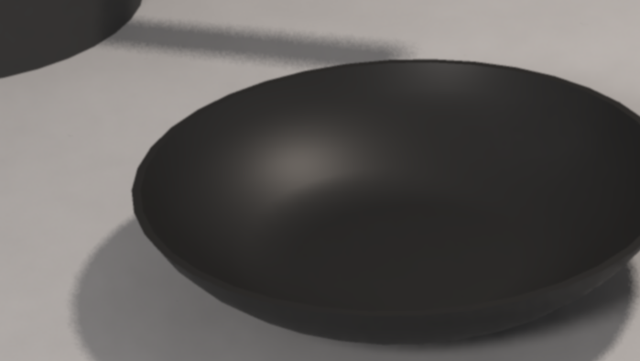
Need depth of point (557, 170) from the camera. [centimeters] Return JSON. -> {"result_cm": 85.3}
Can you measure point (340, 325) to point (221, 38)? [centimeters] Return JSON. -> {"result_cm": 28.2}
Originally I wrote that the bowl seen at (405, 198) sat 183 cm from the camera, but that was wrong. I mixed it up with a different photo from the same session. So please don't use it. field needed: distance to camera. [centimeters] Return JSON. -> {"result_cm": 86.2}
